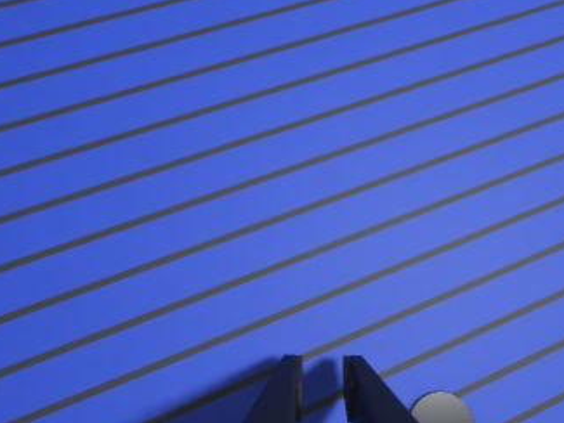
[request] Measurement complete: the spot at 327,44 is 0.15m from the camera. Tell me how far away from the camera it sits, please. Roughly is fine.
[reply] 0.15m.
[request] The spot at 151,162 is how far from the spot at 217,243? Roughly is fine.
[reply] Roughly 0.03m.
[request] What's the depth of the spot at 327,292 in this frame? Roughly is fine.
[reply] Roughly 0.13m.
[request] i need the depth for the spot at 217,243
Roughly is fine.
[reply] Roughly 0.13m.
